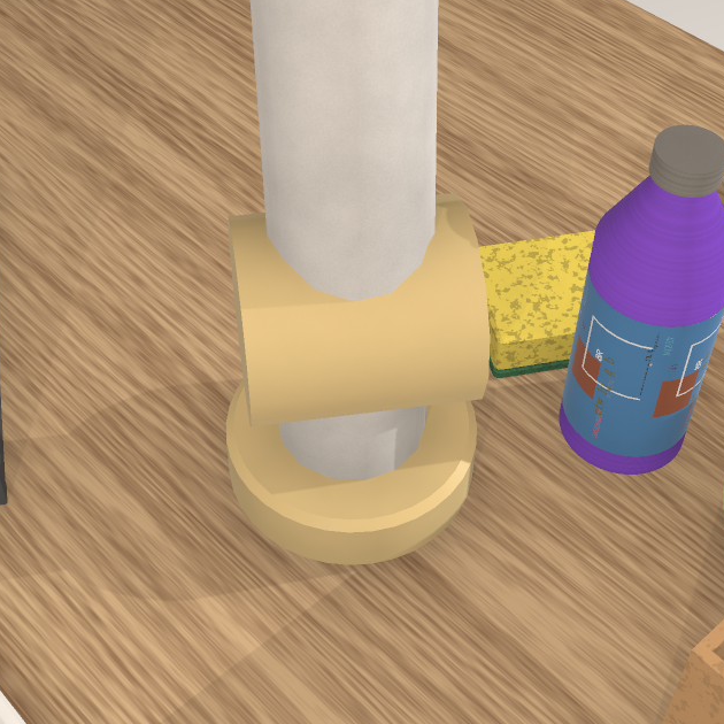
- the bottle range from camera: 0.56 metres
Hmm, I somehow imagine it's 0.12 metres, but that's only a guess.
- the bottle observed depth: 0.56 metres
